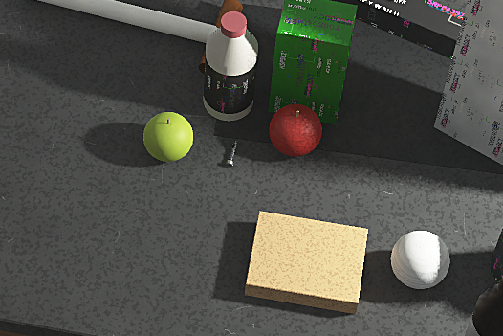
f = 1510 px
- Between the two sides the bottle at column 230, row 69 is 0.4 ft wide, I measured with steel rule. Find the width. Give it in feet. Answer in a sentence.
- The width across the bottle at column 230, row 69 works out to 0.4 ft.
